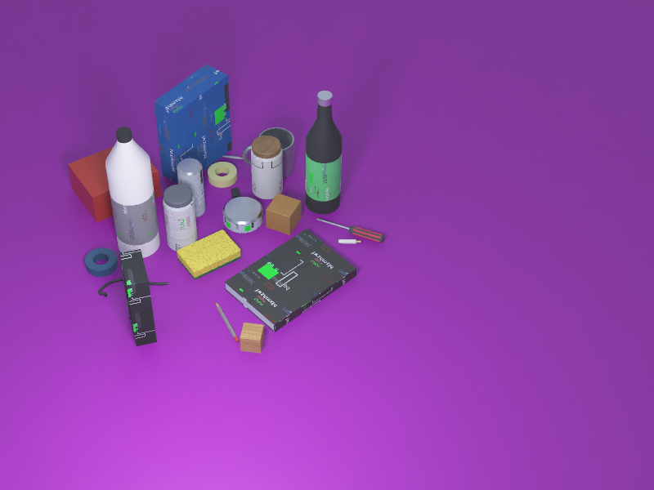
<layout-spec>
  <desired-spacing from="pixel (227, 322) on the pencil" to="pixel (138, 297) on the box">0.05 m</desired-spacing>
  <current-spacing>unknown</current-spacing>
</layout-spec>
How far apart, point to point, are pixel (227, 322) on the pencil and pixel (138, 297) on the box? 0.21 m or so.
